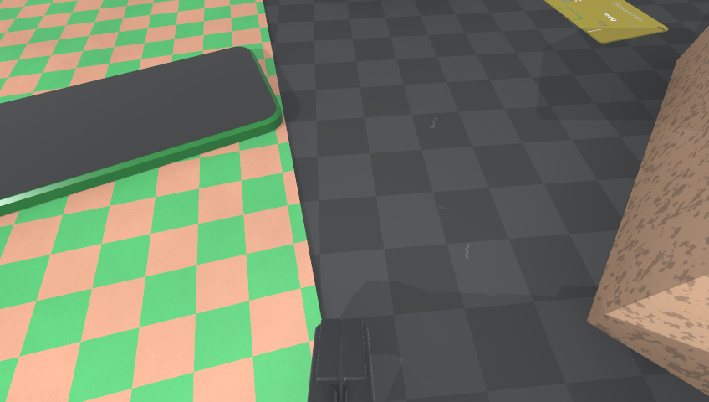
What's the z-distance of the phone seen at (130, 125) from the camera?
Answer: approx. 5.8 in
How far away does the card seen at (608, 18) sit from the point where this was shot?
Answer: approx. 8.5 in
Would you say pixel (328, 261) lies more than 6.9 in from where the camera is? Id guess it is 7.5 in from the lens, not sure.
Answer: no
